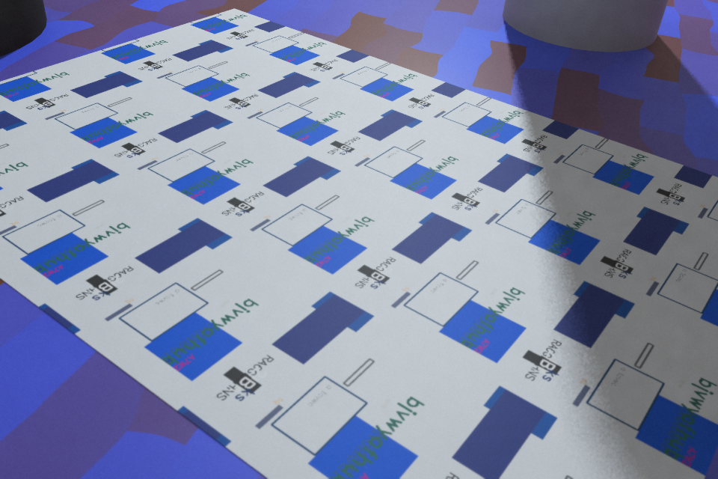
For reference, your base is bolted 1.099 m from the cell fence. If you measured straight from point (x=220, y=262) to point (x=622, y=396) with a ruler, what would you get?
0.118 m
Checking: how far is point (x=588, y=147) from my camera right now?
0.288 m
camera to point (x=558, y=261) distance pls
0.224 m
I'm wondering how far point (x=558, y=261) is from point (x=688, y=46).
0.236 m
